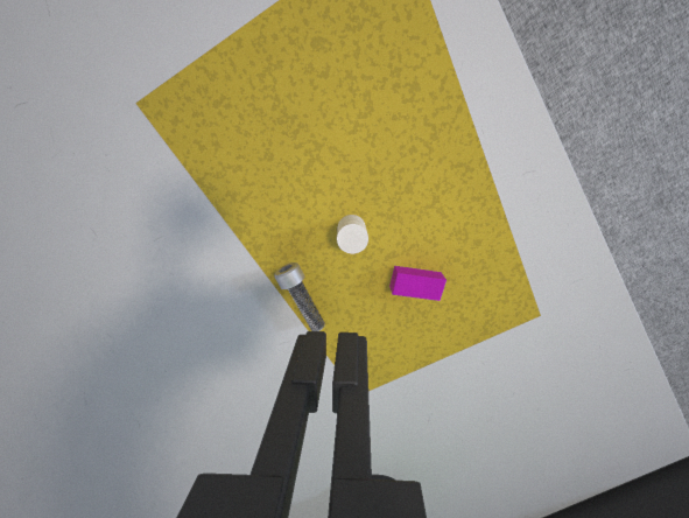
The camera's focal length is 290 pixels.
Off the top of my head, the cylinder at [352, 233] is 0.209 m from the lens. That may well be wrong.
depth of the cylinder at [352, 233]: 0.241 m
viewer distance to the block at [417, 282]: 0.272 m
